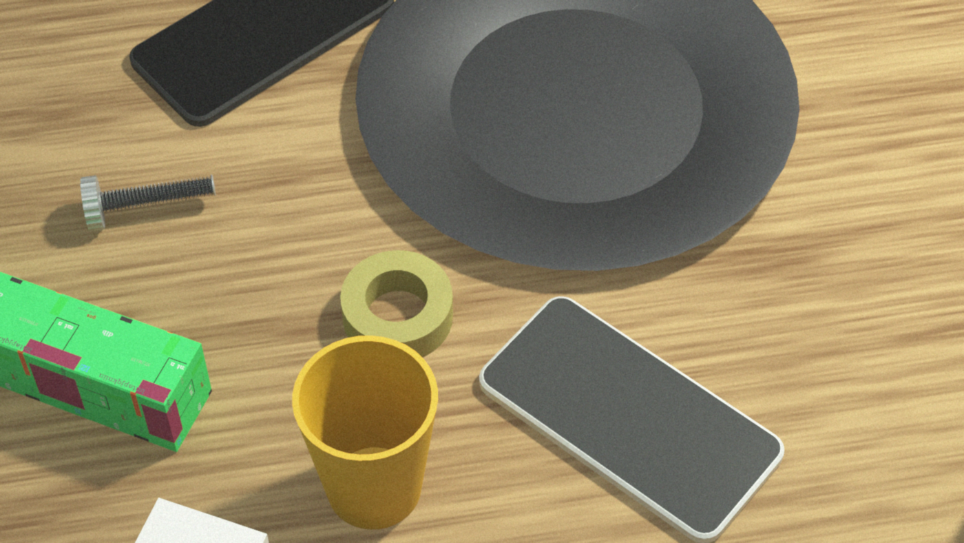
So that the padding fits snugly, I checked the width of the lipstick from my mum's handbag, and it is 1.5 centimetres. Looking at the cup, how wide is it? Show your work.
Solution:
Distance: about 85.1 cm
Edges: (295, 418), (429, 443)
Apparent size = sqrt((429 - 295)^2 + (443 - 418)^2) = 136 px
Focal length: about 1900 px
Physical size = distance * apparent size / focal length = 85.1 * 136 / 1900 = 6.1 cm
